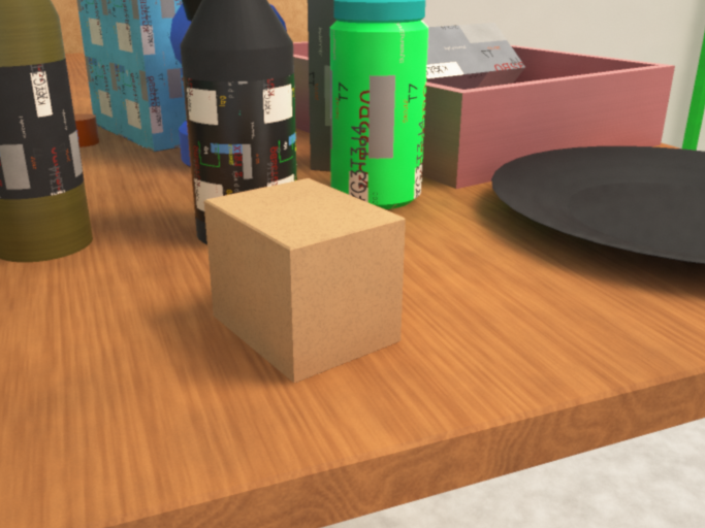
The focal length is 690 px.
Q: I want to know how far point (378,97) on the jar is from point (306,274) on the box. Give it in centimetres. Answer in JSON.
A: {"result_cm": 22}
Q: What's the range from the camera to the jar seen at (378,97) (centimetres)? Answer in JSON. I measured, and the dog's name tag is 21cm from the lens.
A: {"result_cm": 46}
